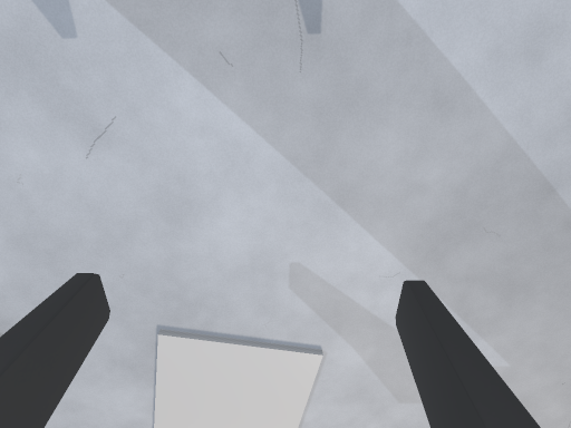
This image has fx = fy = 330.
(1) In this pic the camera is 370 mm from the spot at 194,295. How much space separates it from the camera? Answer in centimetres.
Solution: 37cm
